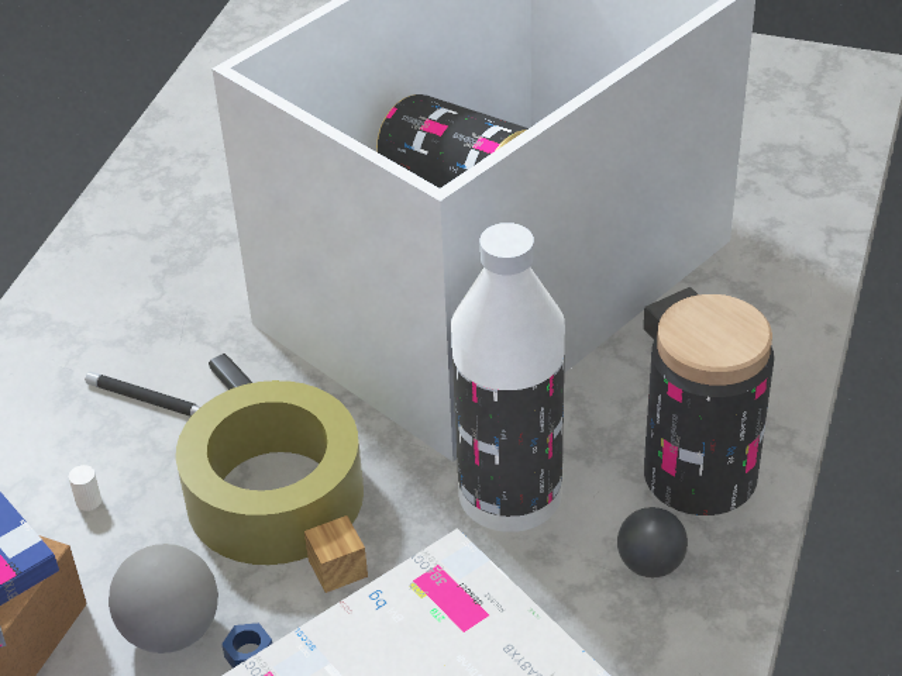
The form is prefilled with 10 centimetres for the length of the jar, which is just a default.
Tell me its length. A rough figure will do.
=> 14 centimetres
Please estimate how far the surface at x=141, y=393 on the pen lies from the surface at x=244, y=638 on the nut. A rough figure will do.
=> 22 centimetres
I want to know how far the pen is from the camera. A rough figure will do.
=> 115 centimetres
